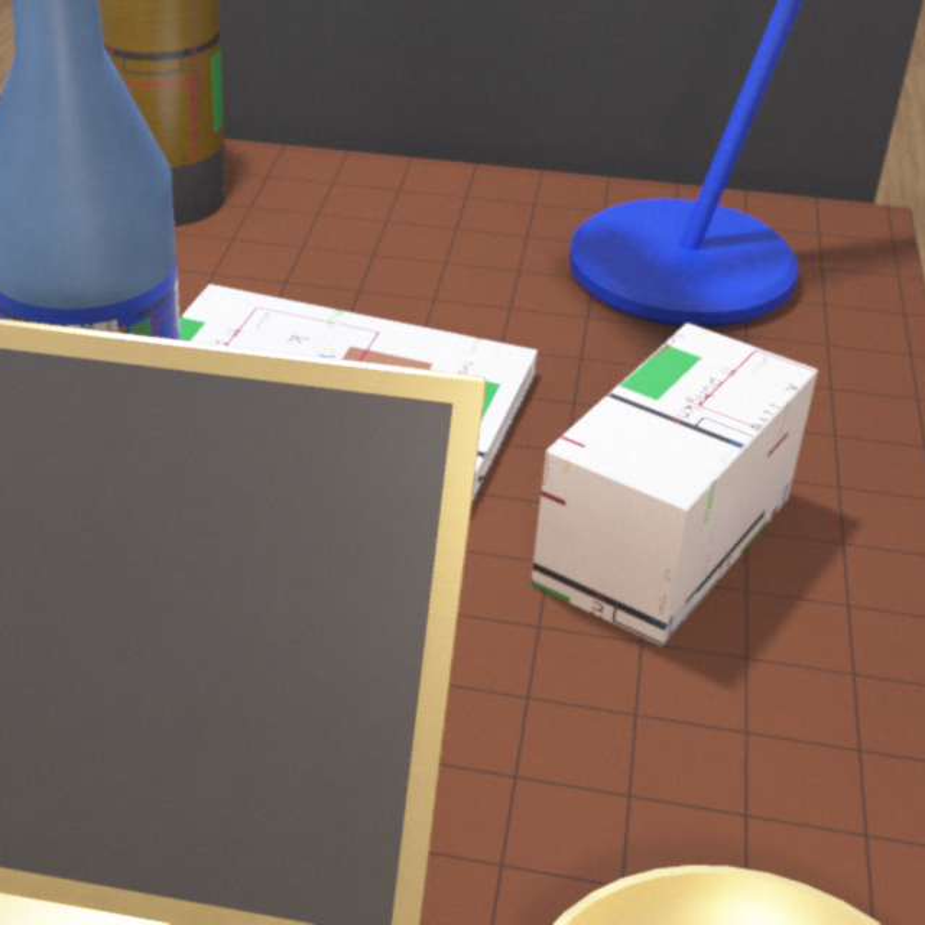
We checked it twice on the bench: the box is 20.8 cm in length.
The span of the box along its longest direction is 20.8 cm.
